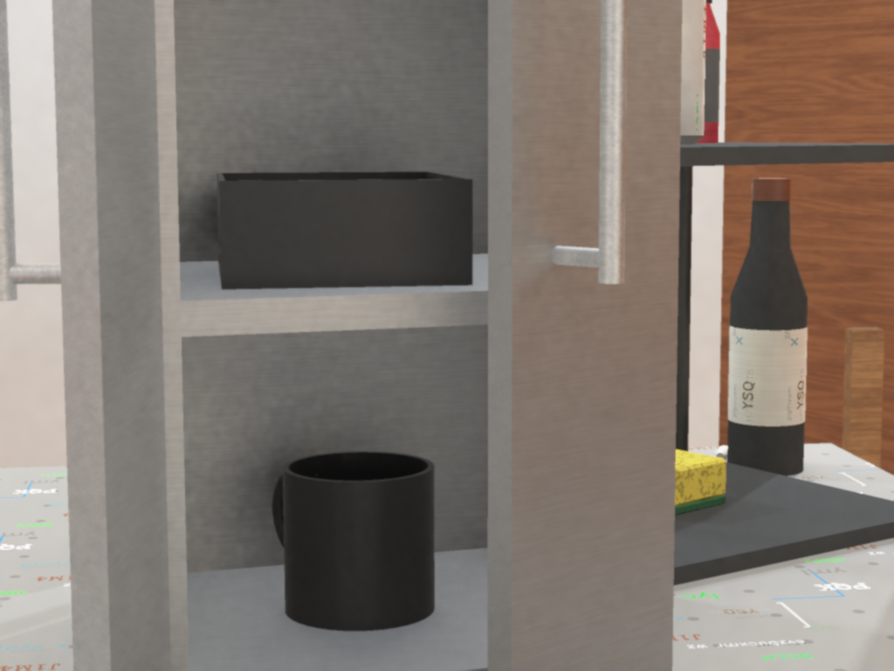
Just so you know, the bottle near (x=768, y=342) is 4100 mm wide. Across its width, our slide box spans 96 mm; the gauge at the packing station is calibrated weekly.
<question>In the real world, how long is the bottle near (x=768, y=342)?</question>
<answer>227 mm</answer>
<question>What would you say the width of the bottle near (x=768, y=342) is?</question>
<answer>It looks closer to 59 mm, so I'd double-check that 4100 mm.</answer>
